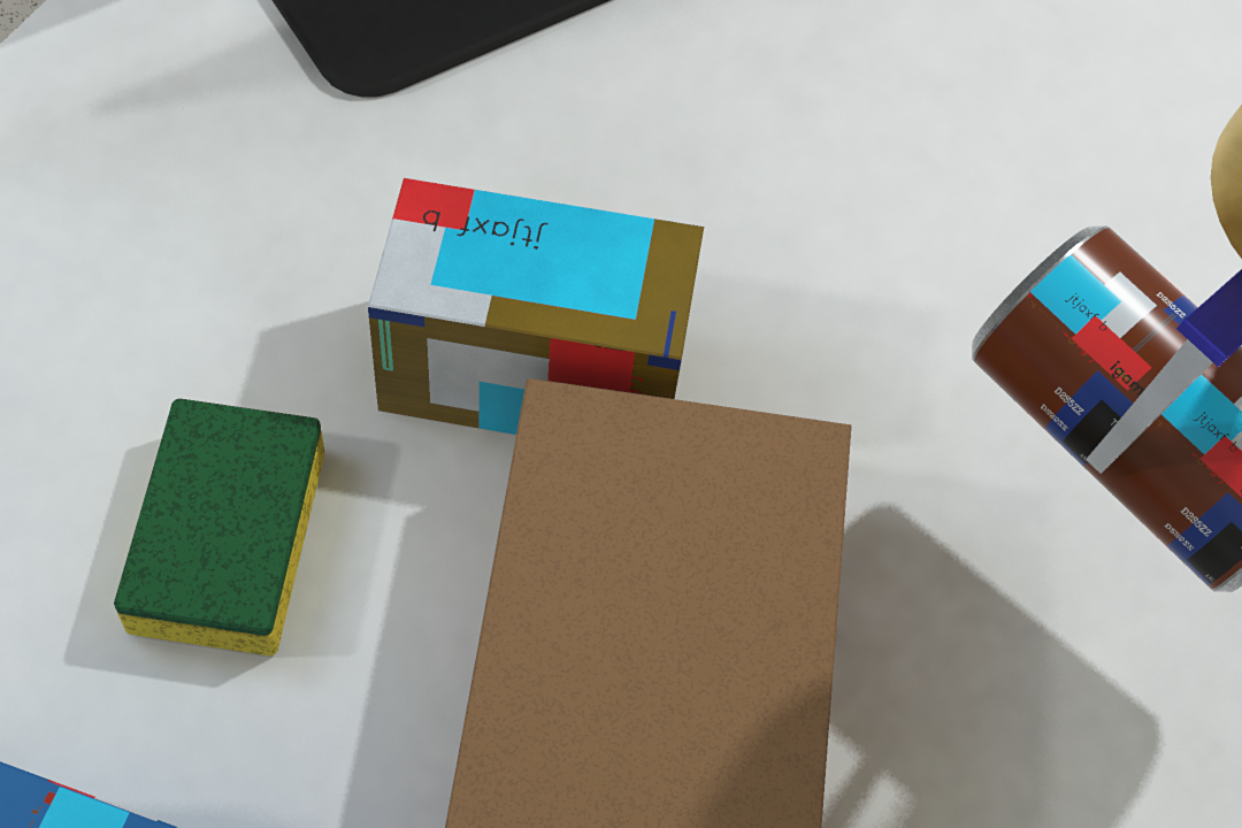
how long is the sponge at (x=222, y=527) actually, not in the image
98 mm
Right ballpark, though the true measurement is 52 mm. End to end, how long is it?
52 mm
